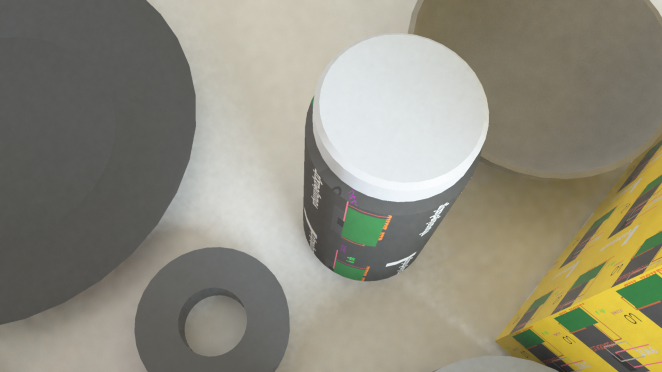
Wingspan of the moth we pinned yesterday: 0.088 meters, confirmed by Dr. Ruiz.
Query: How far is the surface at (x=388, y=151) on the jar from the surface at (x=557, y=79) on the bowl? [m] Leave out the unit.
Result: 0.205
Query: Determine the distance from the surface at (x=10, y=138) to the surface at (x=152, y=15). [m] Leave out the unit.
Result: 0.101
